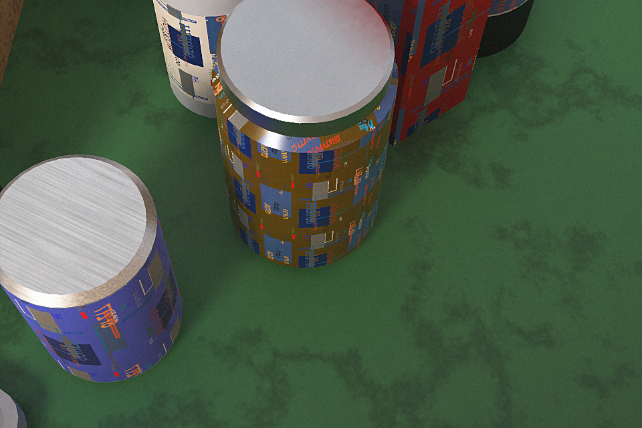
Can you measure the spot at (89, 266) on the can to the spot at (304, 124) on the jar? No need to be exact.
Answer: 11 cm.
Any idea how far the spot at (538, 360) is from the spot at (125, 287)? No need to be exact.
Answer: 22 cm.
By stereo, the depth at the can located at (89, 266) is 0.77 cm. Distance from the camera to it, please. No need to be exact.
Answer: 0.77 cm can't be right. It looks like about 39 cm.
